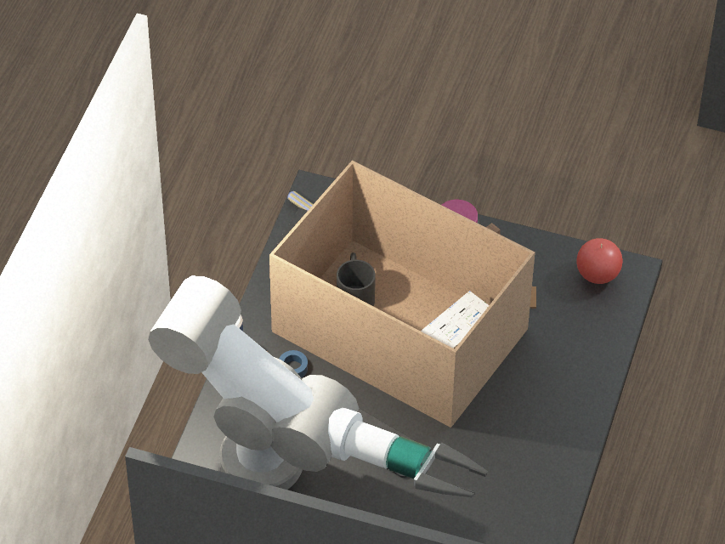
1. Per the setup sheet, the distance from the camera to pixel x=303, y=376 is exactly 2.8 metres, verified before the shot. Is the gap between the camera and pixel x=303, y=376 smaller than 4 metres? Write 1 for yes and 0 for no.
1
